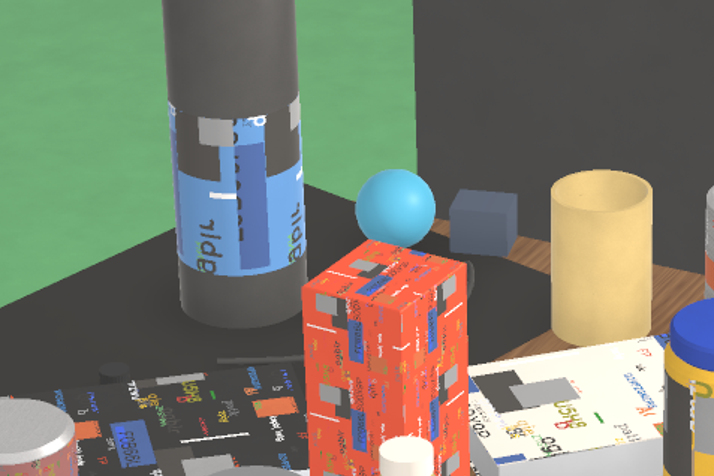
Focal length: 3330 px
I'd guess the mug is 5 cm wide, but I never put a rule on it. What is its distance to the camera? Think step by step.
Physical span ≈ 6.7 cm
Opposite edges: (551, 258), (651, 258)
Apparent span = 651 − 551 = 100 px
Distance from the camera = focal length × physical span ÷ apparent span = 3330 × 6.7 ÷ 100 = 223.1 cm
